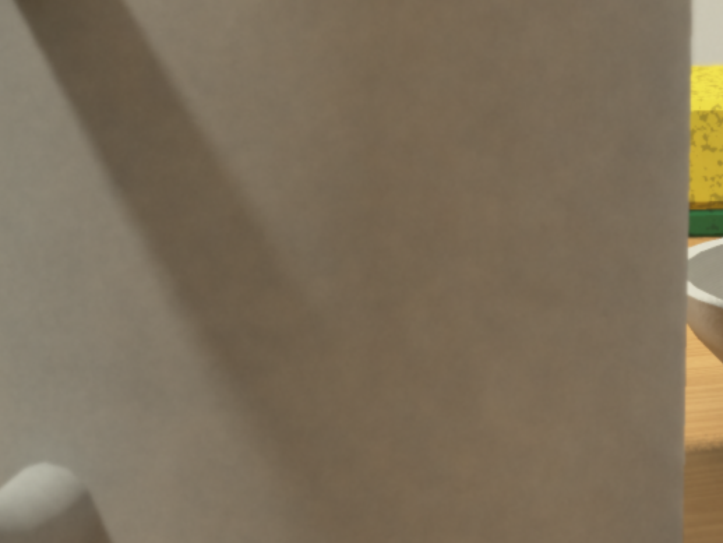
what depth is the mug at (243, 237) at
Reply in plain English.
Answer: Along the camera's viewing axis, the mug at (243, 237) is 8.1 inches out.
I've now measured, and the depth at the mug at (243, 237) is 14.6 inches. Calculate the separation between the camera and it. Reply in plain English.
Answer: The range from the camera to the mug at (243, 237) is 14.6 inches.
